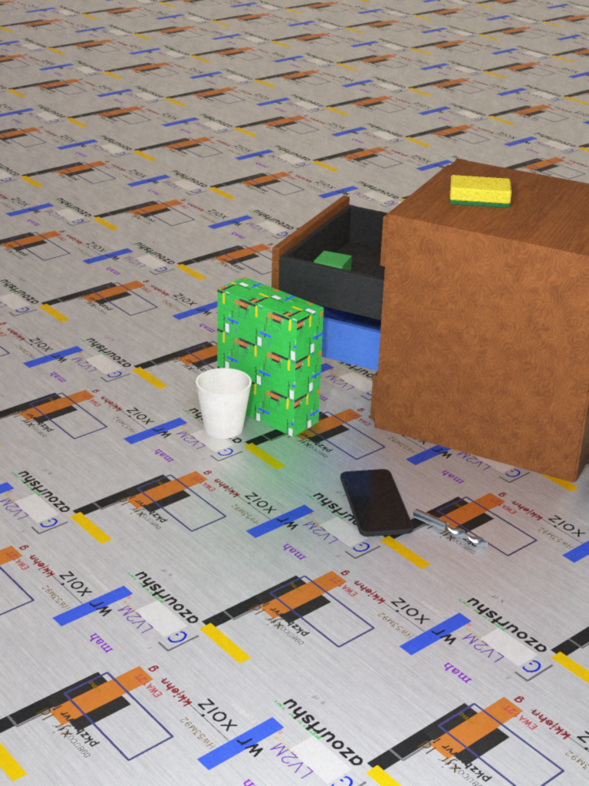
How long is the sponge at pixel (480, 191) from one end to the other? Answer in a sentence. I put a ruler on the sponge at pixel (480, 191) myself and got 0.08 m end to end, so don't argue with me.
The span of the sponge at pixel (480, 191) along its longest direction is 0.08 m.
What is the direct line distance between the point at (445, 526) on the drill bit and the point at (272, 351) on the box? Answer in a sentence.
The distance from the point at (445, 526) on the drill bit to the point at (272, 351) on the box is 0.35 m.
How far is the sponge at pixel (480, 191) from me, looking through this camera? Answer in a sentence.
The camera is separated from the sponge at pixel (480, 191) by 1.73 m.
